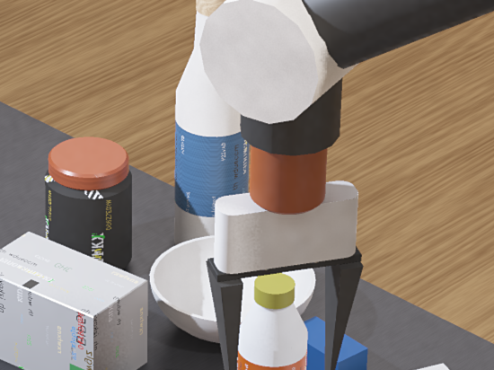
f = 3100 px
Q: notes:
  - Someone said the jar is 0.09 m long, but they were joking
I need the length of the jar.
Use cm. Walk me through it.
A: Distance: about 248.1 cm
Opposite edges: (88, 137), (88, 255)
Size in the image = 255 - 137 = 118 px
Real size = distance * size in the image / focal length = 248.1 * 118 / 3100 = 9.4 cm
